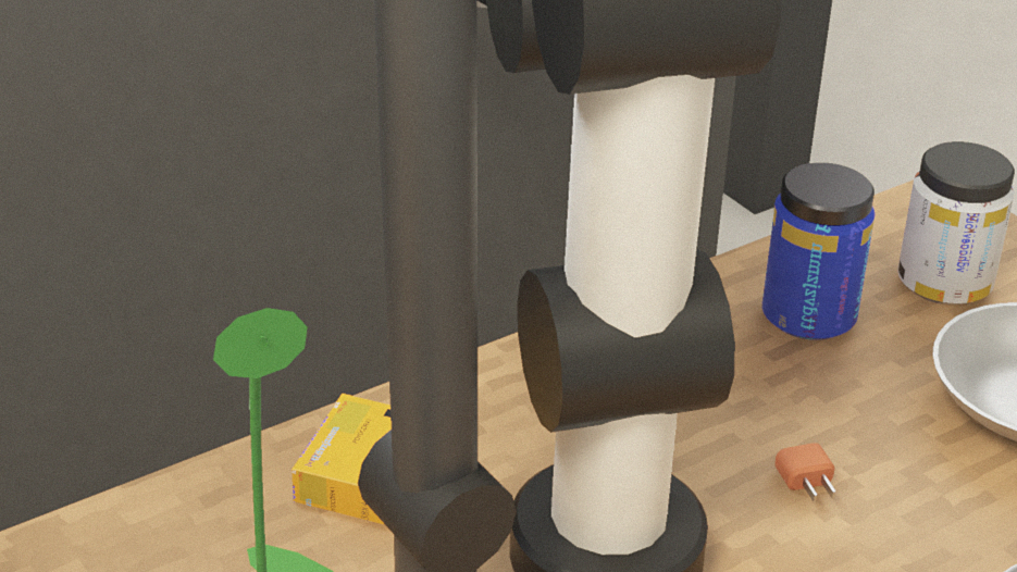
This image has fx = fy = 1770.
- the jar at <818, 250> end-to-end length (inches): 4.9
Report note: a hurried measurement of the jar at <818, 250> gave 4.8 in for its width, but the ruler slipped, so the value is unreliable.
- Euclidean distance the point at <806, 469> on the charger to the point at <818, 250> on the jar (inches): 6.7
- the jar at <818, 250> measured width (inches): 2.7
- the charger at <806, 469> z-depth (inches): 44.5
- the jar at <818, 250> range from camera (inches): 48.2
